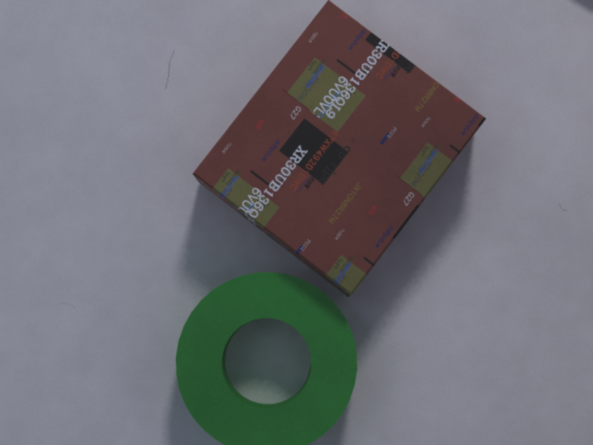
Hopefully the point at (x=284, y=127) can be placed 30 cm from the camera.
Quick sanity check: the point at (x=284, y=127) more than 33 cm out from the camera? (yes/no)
Yes.
